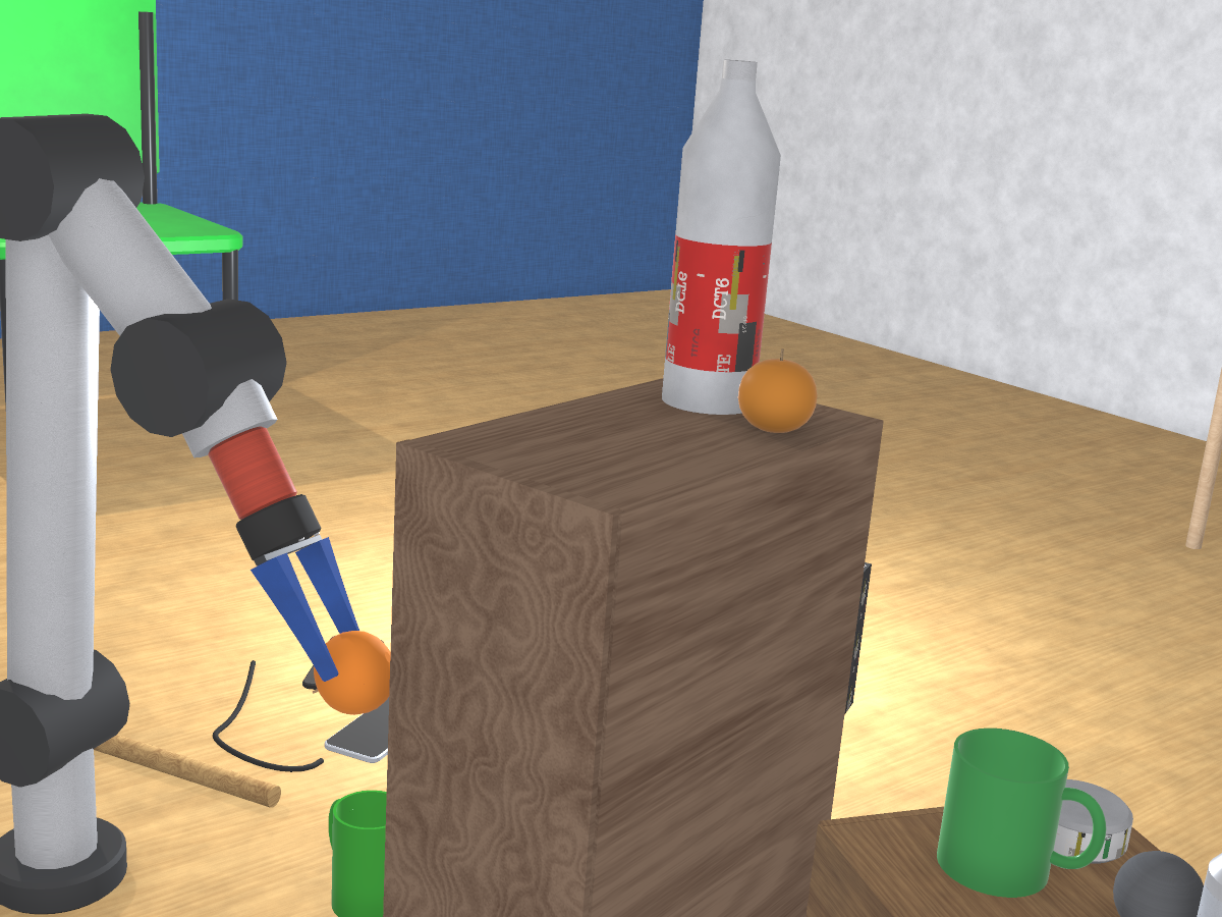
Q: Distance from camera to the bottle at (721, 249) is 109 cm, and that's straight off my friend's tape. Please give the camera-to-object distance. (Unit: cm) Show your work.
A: Distance = 109.0 cm (given)
Answer: 109.0 cm
